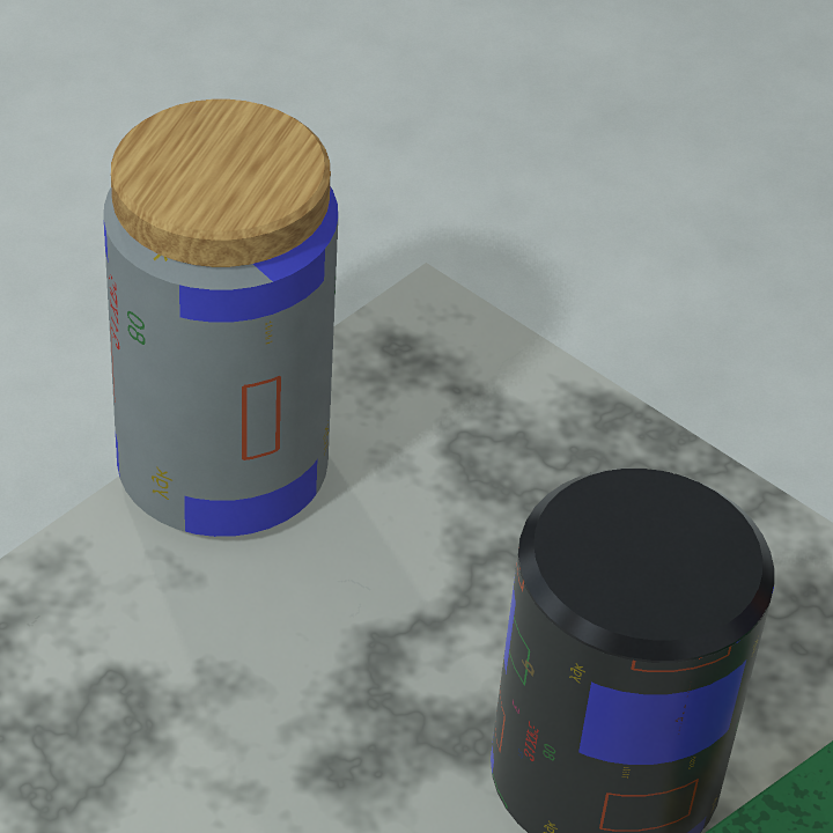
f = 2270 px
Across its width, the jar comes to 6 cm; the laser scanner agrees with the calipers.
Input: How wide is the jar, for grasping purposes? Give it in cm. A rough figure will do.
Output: 6 cm
